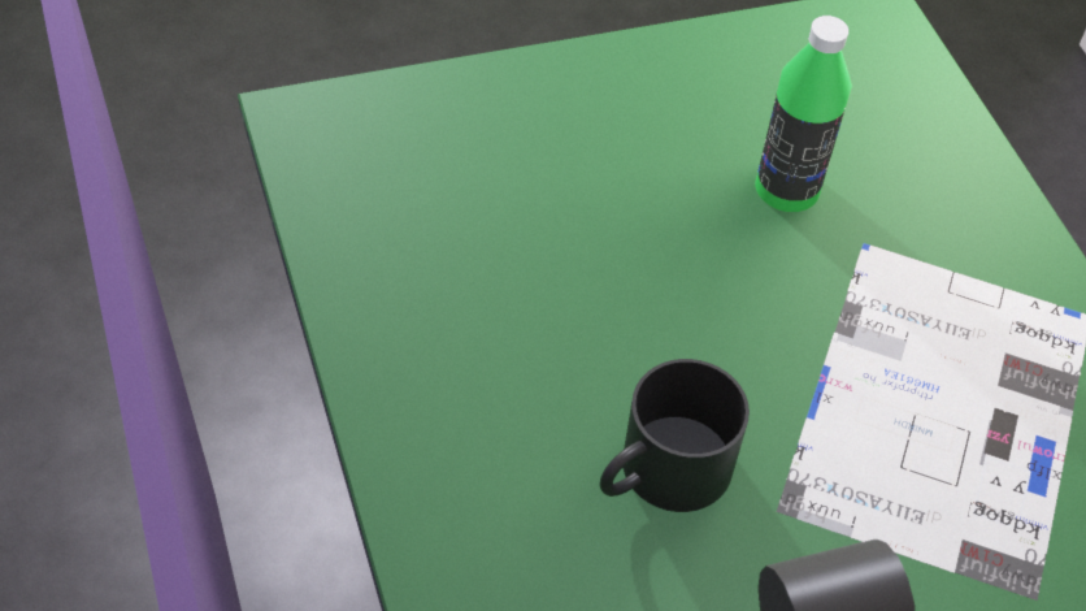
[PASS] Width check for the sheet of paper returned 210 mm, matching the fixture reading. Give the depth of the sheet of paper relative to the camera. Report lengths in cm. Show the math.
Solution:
True span = 21.0 cm (as stated)
Edges: (820, 379), (1062, 458)
Apparent span = sqrt((1062 - 820)**2 + (458 - 379)**2) = 255 px
Focal length ~ 1430 px
Depth = focal length * true span / apparent span = 1430 * 21.0 / 255 = 117.8 cm
